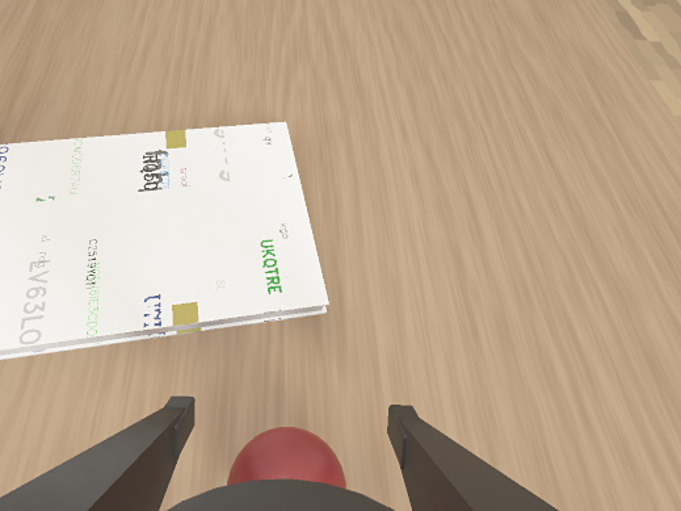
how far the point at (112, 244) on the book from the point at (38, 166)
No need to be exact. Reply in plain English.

A string stretched from the point at (112, 244) on the book to the point at (38, 166) would measure 7 cm.

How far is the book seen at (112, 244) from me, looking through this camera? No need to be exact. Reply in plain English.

Relative to the camera, the book seen at (112, 244) sits at a depth of 20 cm.

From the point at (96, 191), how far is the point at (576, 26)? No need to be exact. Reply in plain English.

The segment joining the point at (96, 191) and the point at (576, 26) has a length of 37 cm.

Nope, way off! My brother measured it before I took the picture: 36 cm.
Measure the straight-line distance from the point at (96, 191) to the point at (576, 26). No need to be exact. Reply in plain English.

Measured point to point, the point at (96, 191) and the point at (576, 26) are 36 cm apart.

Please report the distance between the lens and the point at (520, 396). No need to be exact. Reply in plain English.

In camera coordinates, the point at (520, 396) has a depth of 20 cm.

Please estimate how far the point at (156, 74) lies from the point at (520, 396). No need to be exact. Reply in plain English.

Between the point at (156, 74) and the point at (520, 396), the distance is 27 cm.

